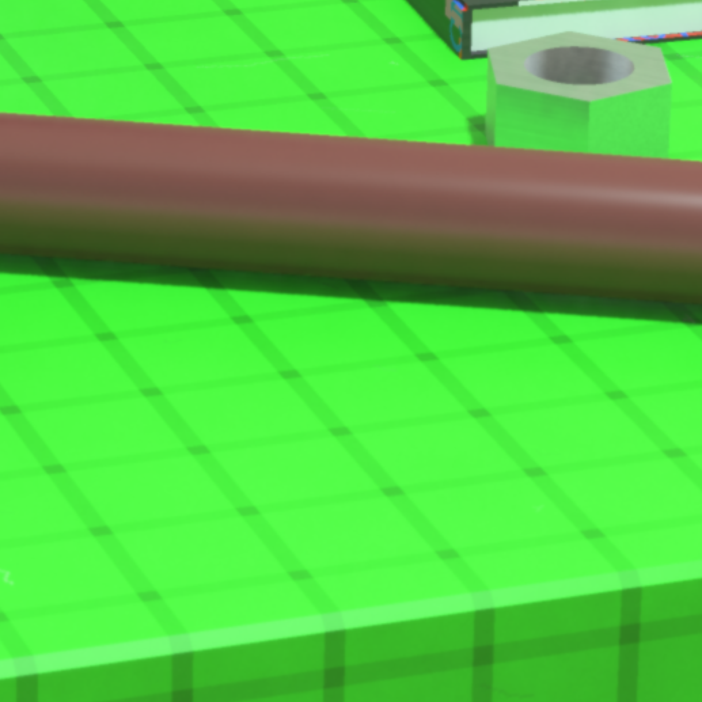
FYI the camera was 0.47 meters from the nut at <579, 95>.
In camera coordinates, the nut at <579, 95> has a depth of 0.47 meters.
